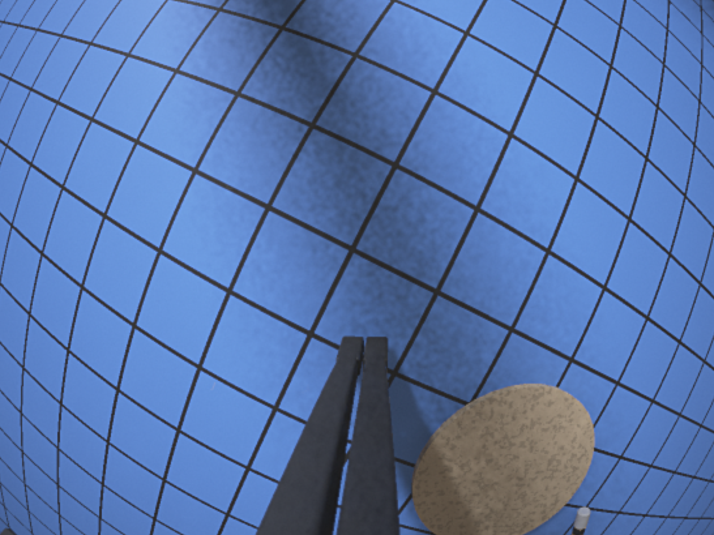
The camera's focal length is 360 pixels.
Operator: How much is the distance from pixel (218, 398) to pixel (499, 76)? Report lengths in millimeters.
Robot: 180 millimeters
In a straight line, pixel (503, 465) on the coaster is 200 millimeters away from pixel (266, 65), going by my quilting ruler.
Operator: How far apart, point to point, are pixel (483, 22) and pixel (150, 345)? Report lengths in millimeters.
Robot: 204 millimeters
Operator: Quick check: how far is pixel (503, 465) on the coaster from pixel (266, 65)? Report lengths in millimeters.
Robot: 200 millimeters
